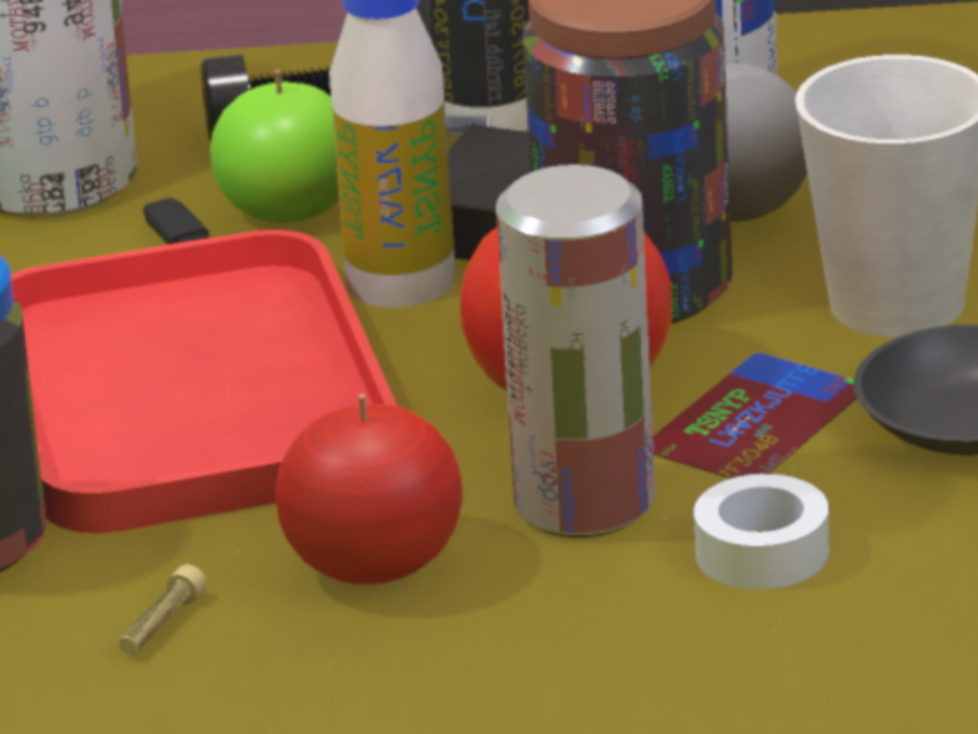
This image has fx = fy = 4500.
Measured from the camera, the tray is 179 cm away.
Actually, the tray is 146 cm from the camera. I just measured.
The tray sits 146 cm from the camera.
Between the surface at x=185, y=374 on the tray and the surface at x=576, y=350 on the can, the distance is 18 cm.
